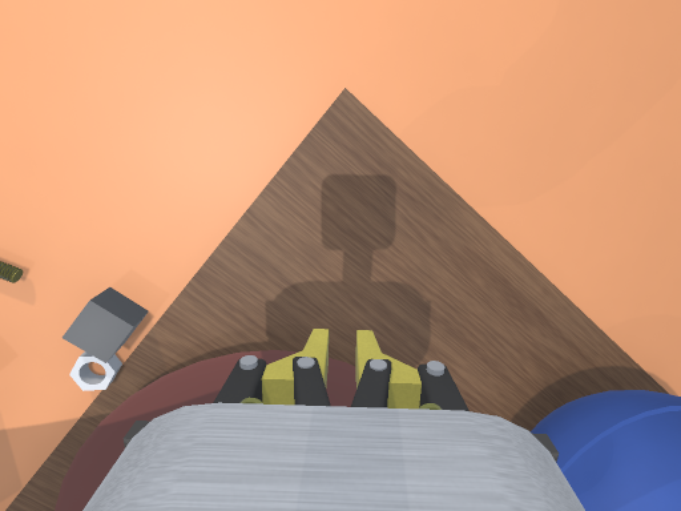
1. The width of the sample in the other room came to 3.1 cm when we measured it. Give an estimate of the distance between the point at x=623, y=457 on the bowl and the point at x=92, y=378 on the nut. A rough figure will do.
about 35 cm
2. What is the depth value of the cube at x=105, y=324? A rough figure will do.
about 19 cm
